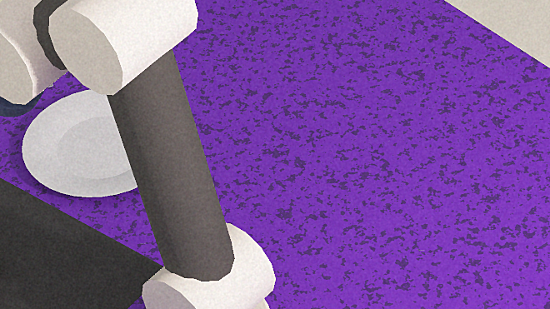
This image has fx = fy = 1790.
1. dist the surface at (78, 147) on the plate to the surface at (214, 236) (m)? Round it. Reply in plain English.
Measured point to point, the surface at (78, 147) on the plate and the surface at (214, 236) are 0.4 m apart.
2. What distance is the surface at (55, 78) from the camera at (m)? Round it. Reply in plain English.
In camera coordinates, the surface at (55, 78) has a depth of 1.9 m.
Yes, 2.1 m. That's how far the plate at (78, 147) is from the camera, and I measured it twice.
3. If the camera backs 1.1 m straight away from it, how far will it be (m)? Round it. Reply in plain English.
That would be 3.2 m.
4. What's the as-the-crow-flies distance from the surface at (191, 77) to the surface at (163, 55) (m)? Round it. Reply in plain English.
A straight line from the surface at (191, 77) to the surface at (163, 55) would be 0.5 m long.
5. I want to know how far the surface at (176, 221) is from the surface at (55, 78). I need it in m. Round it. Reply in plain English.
The surface at (176, 221) and the surface at (55, 78) are 0.2 m apart.
